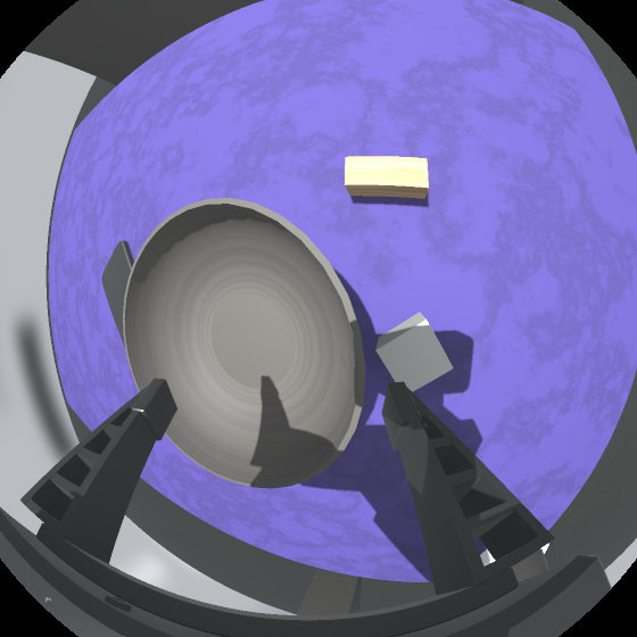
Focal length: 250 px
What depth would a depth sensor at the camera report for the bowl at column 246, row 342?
Roughly 16.9 cm.

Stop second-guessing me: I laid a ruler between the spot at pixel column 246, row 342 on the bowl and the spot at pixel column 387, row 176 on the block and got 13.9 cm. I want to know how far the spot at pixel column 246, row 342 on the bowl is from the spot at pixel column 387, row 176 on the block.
Straight line: 13.9 cm.

